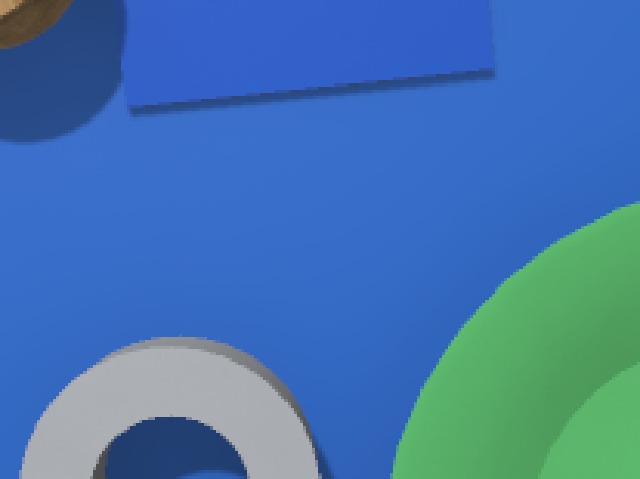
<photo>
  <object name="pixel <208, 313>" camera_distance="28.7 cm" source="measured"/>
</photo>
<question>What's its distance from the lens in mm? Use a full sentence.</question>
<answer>Along the camera's viewing axis, pixel <208, 313> is 287 mm out.</answer>
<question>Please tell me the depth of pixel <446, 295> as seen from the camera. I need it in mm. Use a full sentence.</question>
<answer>Relative to the camera, pixel <446, 295> sits at a depth of 289 mm.</answer>
